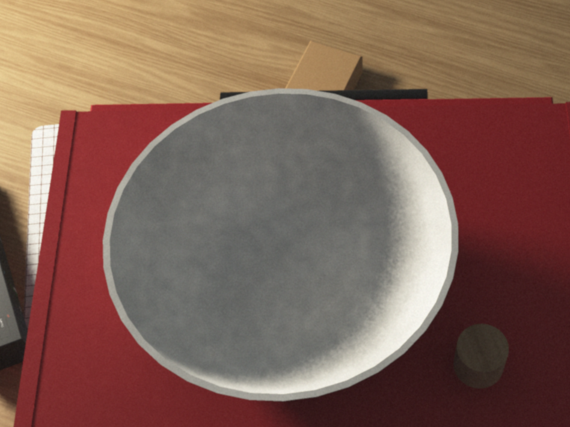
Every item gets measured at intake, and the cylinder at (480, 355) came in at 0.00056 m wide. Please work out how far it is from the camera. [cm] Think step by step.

0.00056 m can't be right, so I'll go by the picture.
Physical size ≈ 2.2 cm
Endpoints: (455, 348), (505, 363)
Apparent size = √((505 - 455)² + (363 - 348)²) = 52 px
Focal length ≈ 1060 px
Depth = focal length × physical size / apparent size = 1060 × 2.2 / 52 = 44.8 cm
